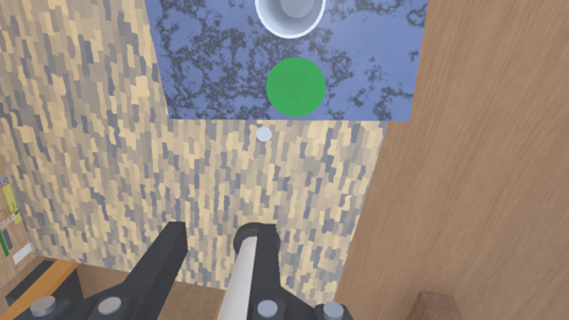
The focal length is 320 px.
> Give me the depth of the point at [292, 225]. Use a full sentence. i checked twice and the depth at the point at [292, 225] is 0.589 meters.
The z-distance from the camera to the point at [292, 225] is 0.589 meters.
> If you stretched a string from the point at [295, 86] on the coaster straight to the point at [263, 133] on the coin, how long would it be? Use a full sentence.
The 3D distance between the point at [295, 86] on the coaster and the point at [263, 133] on the coin comes to 0.094 meters.
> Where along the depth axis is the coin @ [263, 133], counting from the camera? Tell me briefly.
The camera depth at the coin @ [263, 133] is 0.507 meters.
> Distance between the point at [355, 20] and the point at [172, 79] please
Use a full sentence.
Measured in 3D, the distance from the point at [355, 20] to the point at [172, 79] is 0.28 meters.
